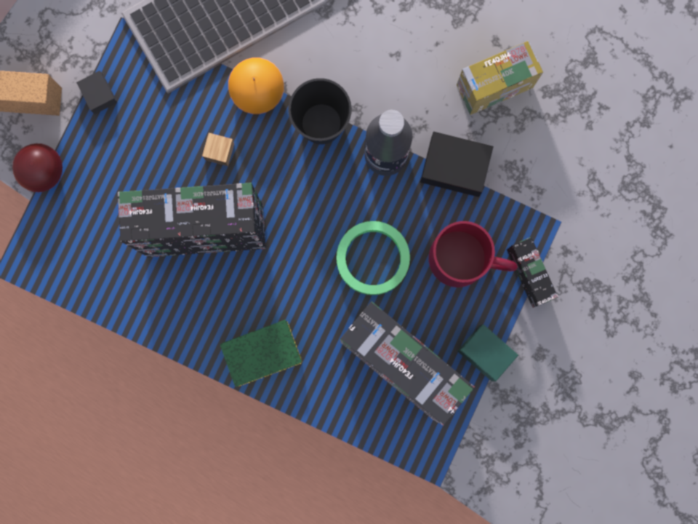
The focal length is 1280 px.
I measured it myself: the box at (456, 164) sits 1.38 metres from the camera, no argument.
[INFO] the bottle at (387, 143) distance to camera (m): 1.28
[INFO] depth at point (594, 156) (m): 1.42
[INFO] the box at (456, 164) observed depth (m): 1.38
